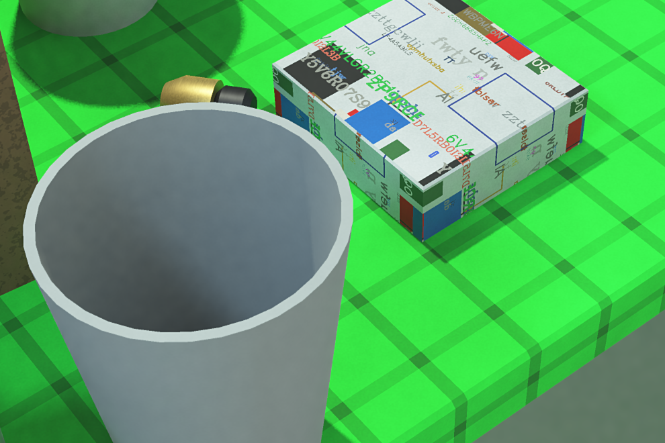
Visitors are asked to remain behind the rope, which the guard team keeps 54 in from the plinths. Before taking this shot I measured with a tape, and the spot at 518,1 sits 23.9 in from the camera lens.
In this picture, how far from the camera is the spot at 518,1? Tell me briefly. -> It's 23.9 in away.
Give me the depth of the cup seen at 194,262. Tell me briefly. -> It's 17.5 in away.
